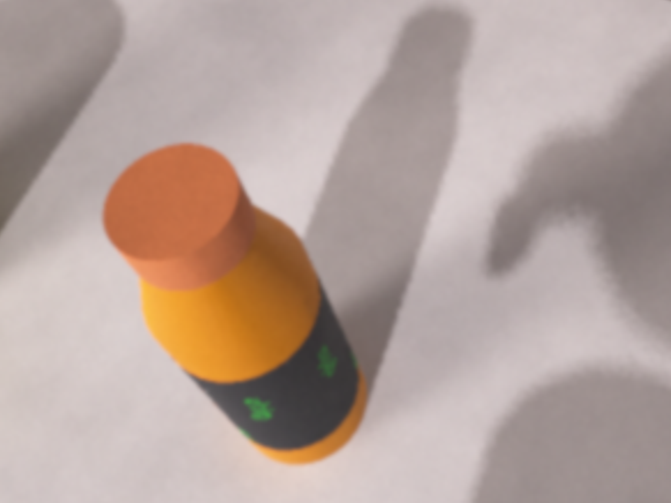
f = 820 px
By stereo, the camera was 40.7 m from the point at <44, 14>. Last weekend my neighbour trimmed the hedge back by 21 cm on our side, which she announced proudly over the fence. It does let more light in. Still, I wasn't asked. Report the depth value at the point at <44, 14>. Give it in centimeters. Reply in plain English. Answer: It looks closer to 40.7 cm, so I'd double-check that 40.7 m.
